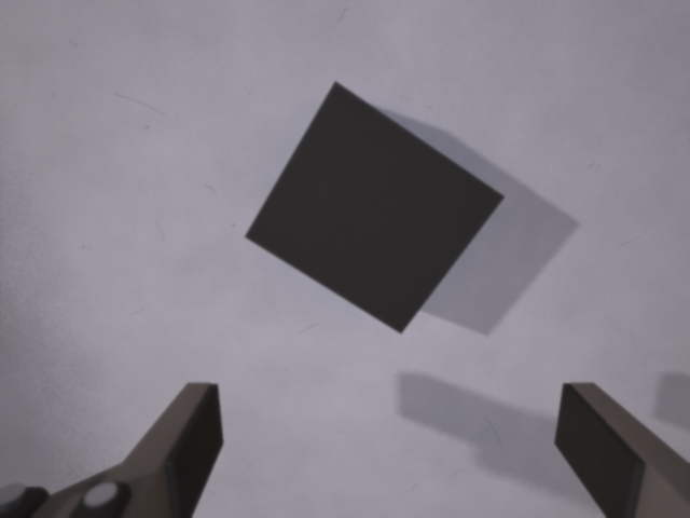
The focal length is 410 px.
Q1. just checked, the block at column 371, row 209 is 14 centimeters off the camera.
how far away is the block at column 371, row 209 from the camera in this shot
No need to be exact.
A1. 14 centimeters

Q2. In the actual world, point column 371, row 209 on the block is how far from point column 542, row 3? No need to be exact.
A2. 10 centimeters

